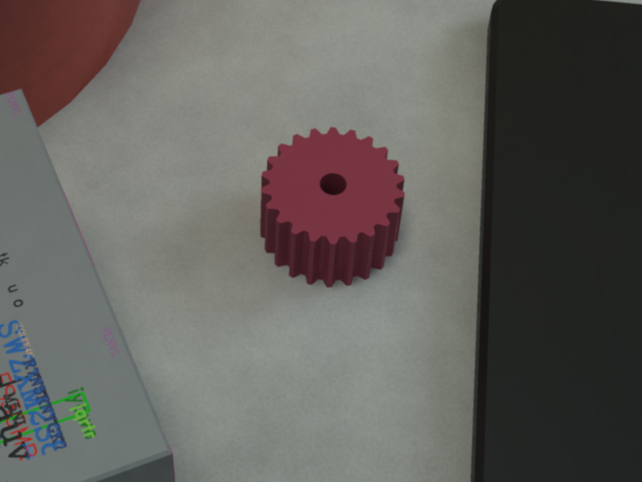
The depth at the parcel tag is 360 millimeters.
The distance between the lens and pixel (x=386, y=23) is 455 millimeters.
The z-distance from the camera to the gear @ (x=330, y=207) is 391 millimeters.
